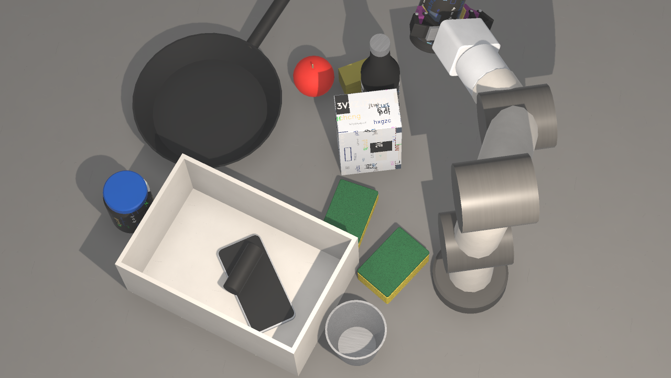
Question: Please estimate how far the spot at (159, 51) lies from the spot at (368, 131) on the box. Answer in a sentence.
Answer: The vector from the spot at (368, 131) on the box to the spot at (159, 51) has a length of 0.41 m.

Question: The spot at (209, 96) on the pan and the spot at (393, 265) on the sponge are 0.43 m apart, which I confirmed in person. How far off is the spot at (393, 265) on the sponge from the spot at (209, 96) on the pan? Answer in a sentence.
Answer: From the spot at (209, 96) on the pan to the spot at (393, 265) on the sponge it is 0.43 m.

